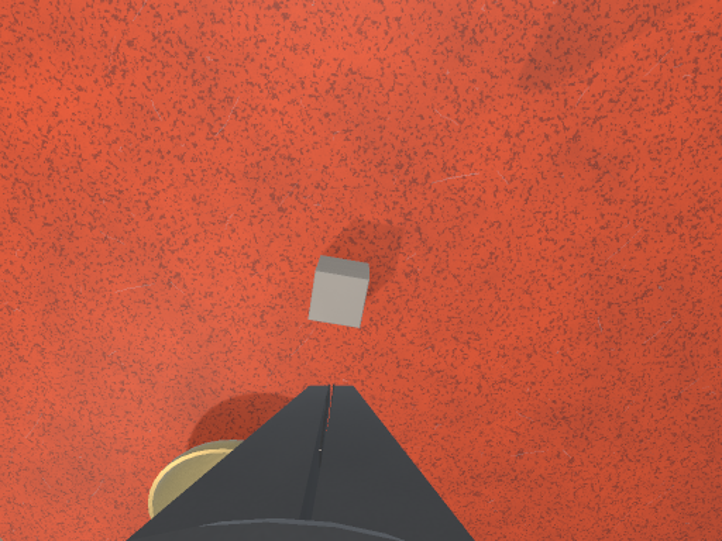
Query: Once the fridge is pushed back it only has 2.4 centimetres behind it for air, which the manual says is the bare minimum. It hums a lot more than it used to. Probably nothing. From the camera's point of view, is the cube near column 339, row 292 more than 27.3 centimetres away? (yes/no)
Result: no
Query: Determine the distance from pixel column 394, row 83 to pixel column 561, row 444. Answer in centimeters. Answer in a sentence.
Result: My estimate is 27.8 centimetres.
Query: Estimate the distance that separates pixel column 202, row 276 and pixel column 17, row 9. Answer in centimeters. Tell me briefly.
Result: Somewhere around 16.8 centimetres.
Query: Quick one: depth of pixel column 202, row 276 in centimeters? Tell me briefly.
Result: Approximately 26.2 centimetres.
